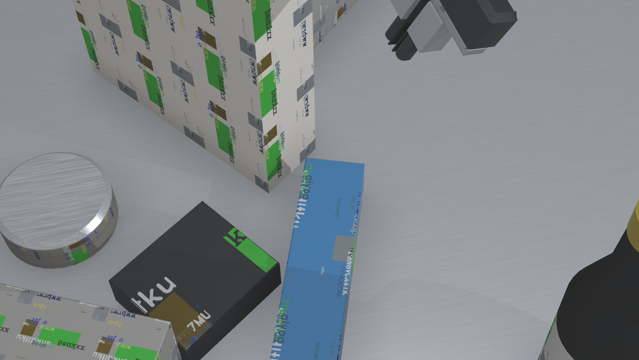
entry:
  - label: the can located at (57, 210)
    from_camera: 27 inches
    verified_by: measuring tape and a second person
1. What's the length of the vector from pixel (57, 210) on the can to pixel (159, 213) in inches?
3 inches.
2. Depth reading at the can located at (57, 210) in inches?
27 inches.
